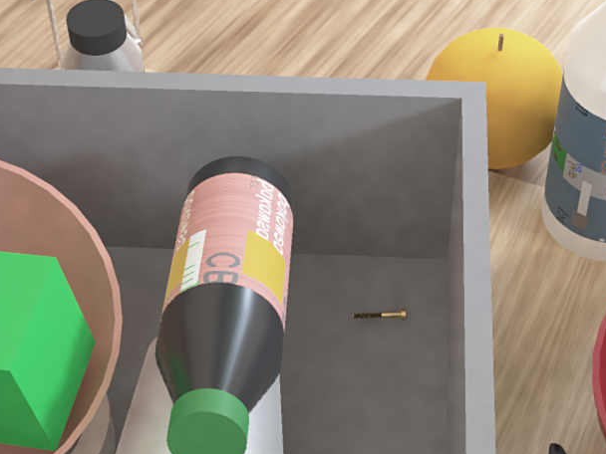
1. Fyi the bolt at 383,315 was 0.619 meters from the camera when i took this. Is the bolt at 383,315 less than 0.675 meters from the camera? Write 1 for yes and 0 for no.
1
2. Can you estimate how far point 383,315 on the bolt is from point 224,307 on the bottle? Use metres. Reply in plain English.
It comes to 0.15 meters.
